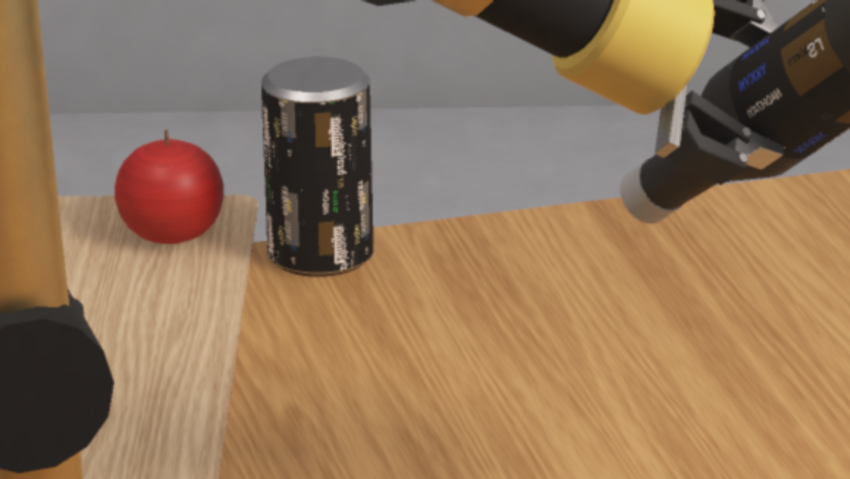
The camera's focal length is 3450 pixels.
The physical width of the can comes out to 7 cm.
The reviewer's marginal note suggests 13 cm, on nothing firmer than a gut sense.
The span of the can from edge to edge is 7 cm.
